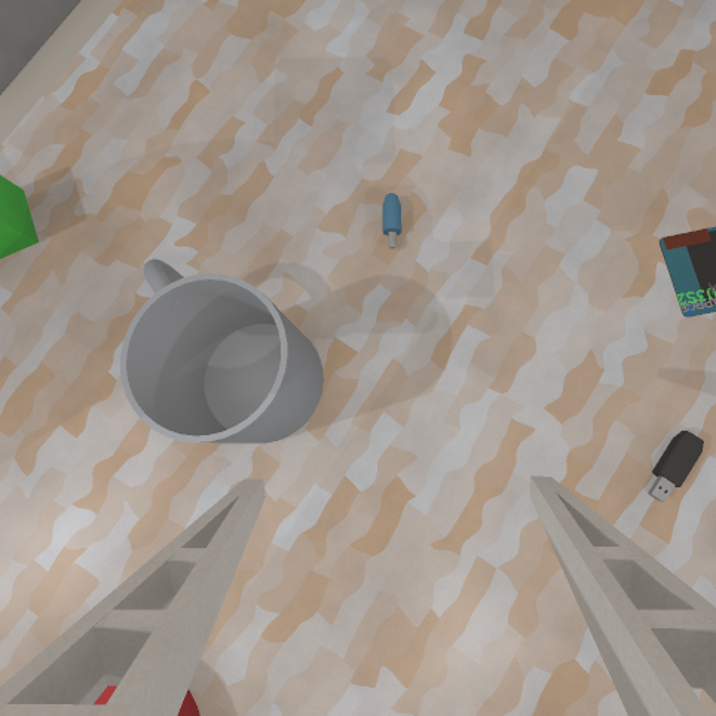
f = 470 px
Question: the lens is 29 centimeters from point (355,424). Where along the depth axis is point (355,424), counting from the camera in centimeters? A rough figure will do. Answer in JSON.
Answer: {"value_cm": 29}

